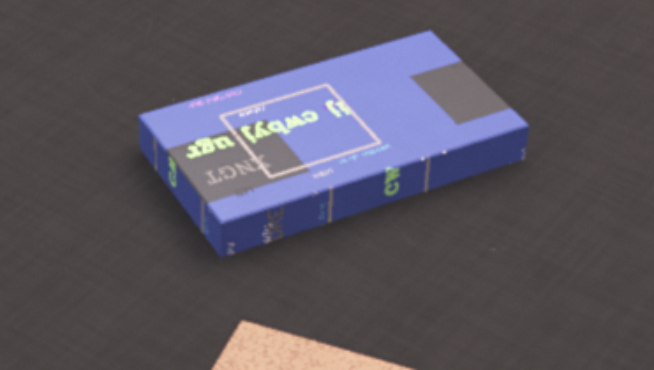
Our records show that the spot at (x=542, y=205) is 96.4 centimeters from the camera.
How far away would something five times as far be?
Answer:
Going by the figure you gave, it's 482 centimeters.
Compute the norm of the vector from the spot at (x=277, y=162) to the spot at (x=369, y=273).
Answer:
8.2 centimeters
